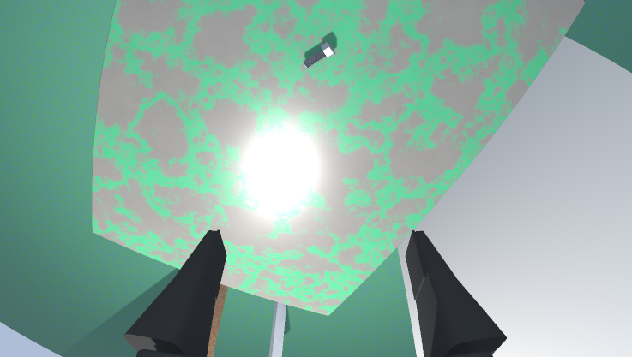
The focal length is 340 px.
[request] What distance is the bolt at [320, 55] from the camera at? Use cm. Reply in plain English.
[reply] Relative to the camera, the bolt at [320, 55] sits at a depth of 36.7 centimeters.
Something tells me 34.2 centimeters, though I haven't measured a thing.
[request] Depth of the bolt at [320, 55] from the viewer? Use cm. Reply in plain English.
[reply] In camera coordinates, the bolt at [320, 55] has a depth of 36.7 centimeters.
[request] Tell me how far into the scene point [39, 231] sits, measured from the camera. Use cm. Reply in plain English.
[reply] The depth of point [39, 231] is 156.7 centimeters.
